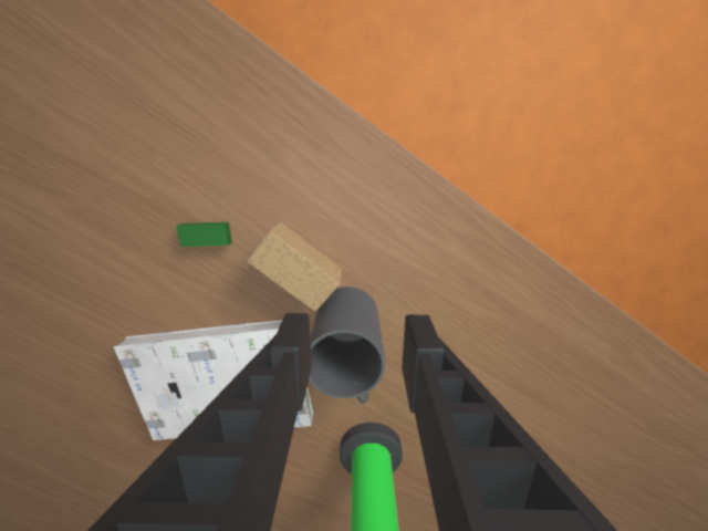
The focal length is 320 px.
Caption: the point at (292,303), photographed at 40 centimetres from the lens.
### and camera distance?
40 centimetres

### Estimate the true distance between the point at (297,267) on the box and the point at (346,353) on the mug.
12.9 centimetres

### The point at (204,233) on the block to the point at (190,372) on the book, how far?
18.3 centimetres

